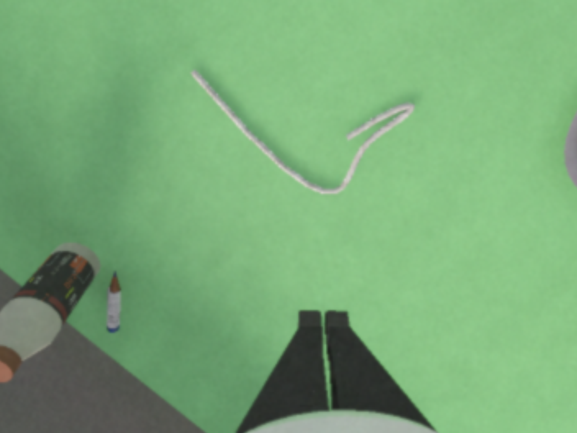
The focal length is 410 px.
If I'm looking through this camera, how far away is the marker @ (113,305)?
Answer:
47.2 centimeters
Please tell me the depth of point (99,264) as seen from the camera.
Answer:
45.5 centimeters
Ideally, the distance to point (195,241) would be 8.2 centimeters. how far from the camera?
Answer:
43.7 centimeters
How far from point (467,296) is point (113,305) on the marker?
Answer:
40.2 centimeters
